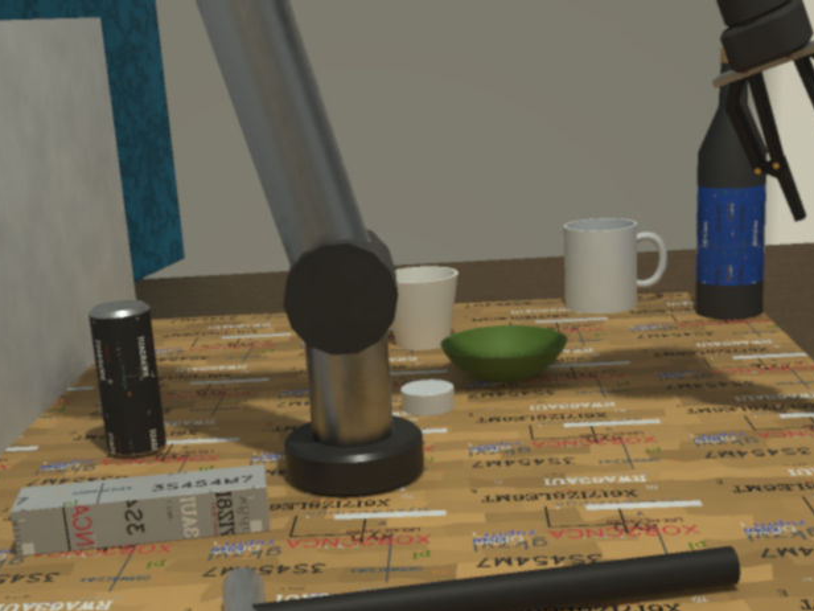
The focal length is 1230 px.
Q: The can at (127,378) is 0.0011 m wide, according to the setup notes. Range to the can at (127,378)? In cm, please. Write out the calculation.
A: 0.0011 m can't be right, so I'll go by the picture.
Real span ≈ 5.1 cm
Opposite edges: (98, 382), (157, 375)
Apparent span = √((157 − 98)² + (382 − 375)²) = 59 px
Distance from the camera = focal length × real span / apparent span = 1230 × 5.1 / 59 = 106.3 cm
